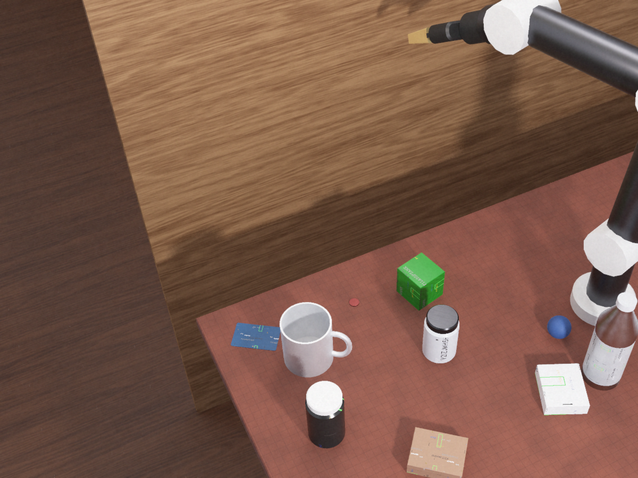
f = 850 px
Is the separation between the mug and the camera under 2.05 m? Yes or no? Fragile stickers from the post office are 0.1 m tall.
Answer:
Yes.
